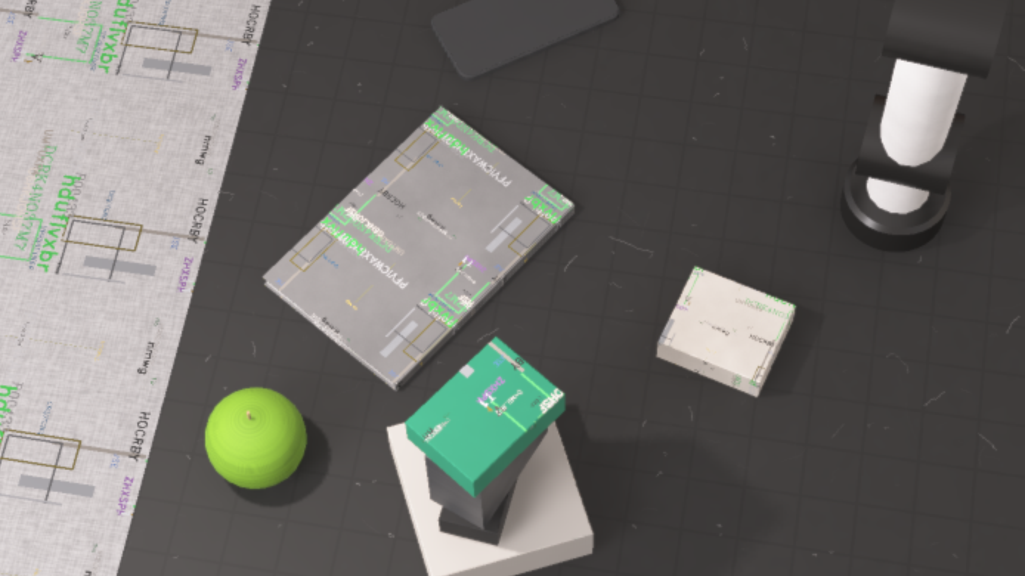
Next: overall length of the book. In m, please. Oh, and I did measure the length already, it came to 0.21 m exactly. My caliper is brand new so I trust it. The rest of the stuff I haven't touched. 0.21 m
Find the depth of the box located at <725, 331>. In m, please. 1.61 m
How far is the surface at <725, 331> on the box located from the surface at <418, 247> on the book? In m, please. 0.25 m
